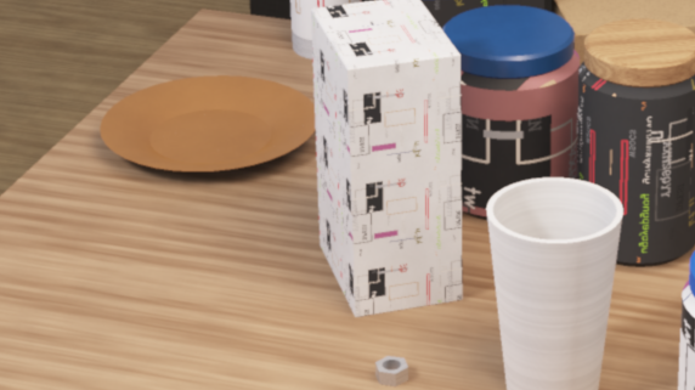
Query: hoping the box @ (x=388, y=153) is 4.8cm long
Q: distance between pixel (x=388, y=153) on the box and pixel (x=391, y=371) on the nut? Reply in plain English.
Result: Measured point to point, pixel (x=388, y=153) on the box and pixel (x=391, y=371) on the nut are 11.9cm apart.
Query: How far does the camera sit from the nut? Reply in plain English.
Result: The z-distance from the camera to the nut is 116.1cm.
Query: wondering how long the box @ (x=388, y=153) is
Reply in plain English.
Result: The true length of the box @ (x=388, y=153), not its pixel size, is 17.7cm.
